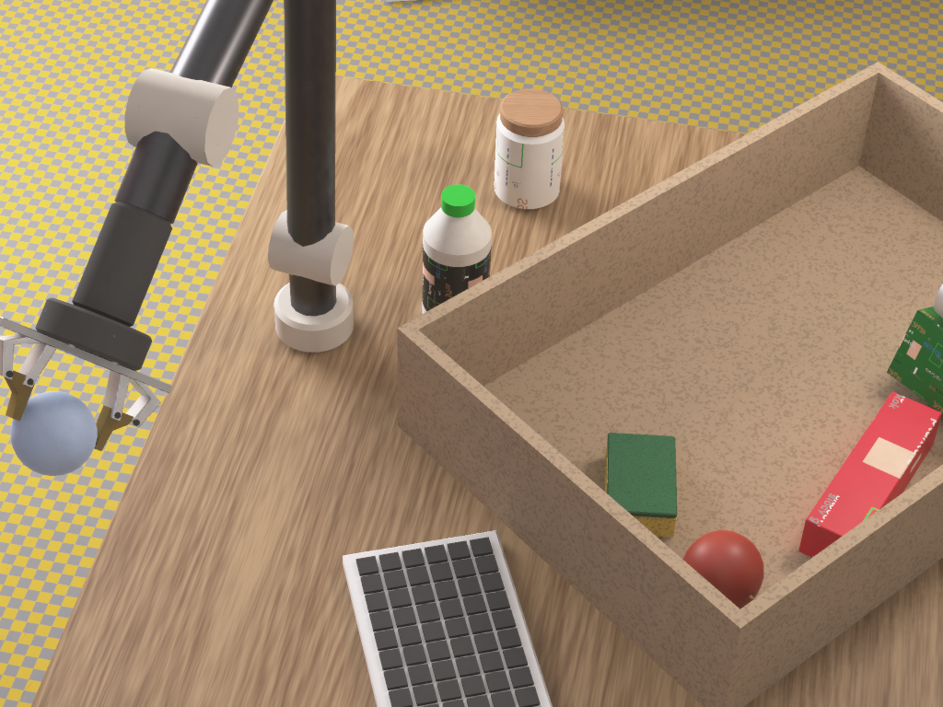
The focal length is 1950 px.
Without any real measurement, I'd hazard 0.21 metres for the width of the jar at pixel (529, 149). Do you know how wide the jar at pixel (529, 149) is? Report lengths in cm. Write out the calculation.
Distance ≈ 187.8 cm
Edge pixels: (495, 147), (561, 150)
Apparent span = √((561 - 495)² + (150 - 147)²) = 66 px
Actual span = distance × apparent span / focal length = 187.8 × 66 / 1950 = 6.4 cm
